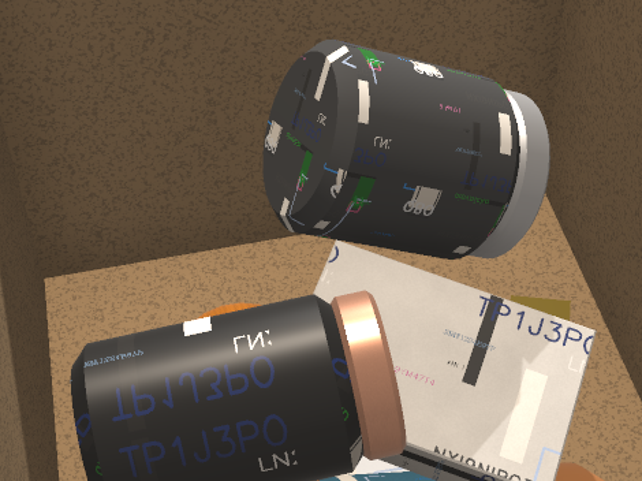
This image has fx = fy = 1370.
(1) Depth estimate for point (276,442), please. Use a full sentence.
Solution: Seen from the camera, point (276,442) lies at a depth of 454 mm.
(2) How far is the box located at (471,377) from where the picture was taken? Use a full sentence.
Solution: In camera coordinates, the box located at (471,377) has a depth of 526 mm.
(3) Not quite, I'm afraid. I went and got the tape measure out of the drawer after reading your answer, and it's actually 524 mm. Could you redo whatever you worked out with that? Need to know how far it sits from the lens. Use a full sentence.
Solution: The camera depth at the box located at (471,377) is 524 mm.
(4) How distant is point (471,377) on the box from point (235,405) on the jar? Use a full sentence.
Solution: Going straight from point (235,405) on the jar to point (471,377) on the box covers 114 mm.
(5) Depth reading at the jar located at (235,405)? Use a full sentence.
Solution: Measured from the camera, the jar located at (235,405) is 449 mm away.
